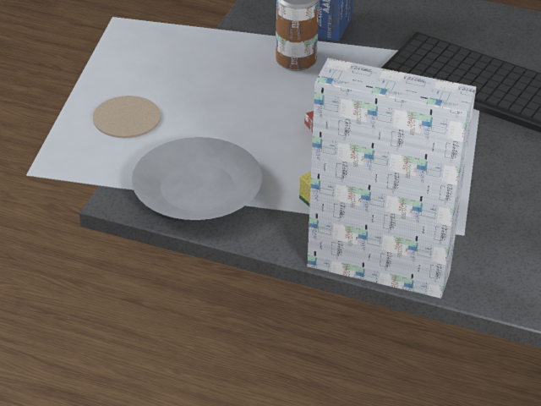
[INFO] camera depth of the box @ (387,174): 1.53 m.
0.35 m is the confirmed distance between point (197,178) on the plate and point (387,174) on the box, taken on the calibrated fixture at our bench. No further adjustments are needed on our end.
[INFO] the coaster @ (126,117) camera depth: 1.83 m.
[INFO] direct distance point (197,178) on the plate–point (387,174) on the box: 0.35 m.
